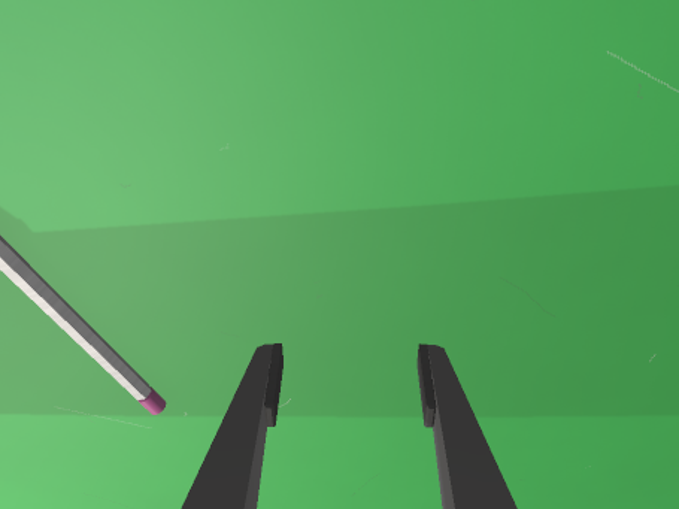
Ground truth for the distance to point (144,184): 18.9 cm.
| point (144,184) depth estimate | 18.9 cm |
